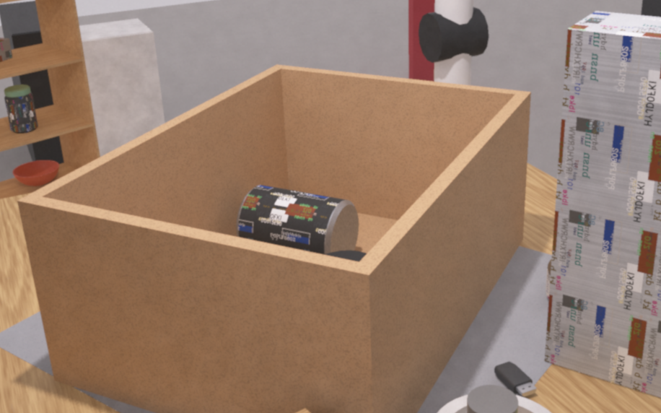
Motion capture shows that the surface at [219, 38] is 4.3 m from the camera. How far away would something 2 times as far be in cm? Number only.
860
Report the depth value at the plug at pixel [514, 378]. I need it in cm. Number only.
69.3
